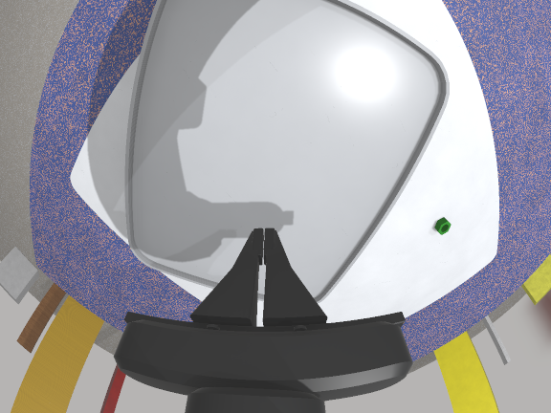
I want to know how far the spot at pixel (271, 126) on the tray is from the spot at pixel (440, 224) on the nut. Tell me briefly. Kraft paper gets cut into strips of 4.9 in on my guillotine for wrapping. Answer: 7.6 in or so.
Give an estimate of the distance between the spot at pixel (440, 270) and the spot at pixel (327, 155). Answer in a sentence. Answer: I get 9.2 in.
